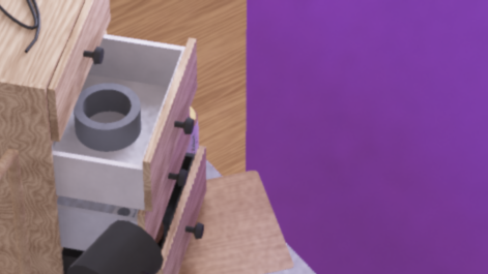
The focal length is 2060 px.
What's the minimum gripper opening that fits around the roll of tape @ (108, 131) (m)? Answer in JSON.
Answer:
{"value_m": 0.1}
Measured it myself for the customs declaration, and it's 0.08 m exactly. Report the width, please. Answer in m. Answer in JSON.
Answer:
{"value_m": 0.08}
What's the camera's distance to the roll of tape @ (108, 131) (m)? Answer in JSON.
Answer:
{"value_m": 2.52}
